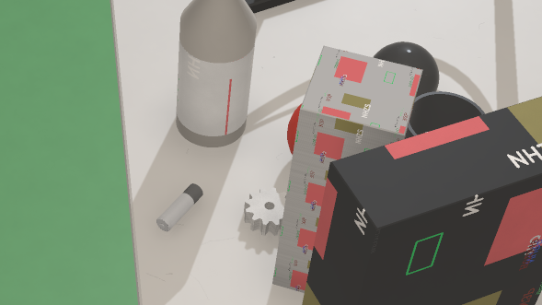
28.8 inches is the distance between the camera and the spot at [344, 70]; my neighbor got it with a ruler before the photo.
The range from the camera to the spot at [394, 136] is 27.6 inches.
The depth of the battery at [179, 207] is 34.1 inches.
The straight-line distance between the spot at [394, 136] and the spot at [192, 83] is 9.1 inches.
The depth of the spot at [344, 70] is 28.8 inches.
